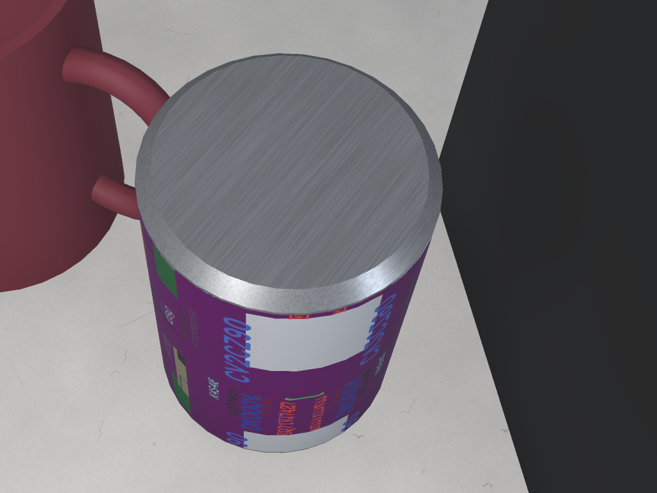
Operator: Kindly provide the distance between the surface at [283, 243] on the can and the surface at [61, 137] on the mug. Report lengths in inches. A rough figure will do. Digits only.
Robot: 4
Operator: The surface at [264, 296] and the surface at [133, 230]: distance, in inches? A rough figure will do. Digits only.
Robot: 6
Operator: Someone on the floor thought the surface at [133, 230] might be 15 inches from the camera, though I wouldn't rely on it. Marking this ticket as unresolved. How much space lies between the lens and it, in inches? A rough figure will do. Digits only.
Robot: 14
